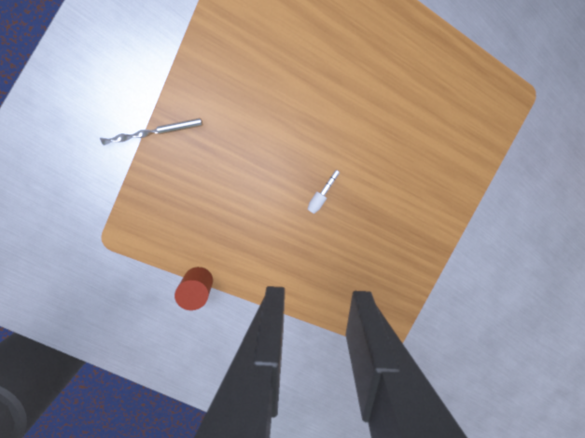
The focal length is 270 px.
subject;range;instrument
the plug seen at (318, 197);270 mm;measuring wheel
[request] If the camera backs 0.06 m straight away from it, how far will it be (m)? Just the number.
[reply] 0.33
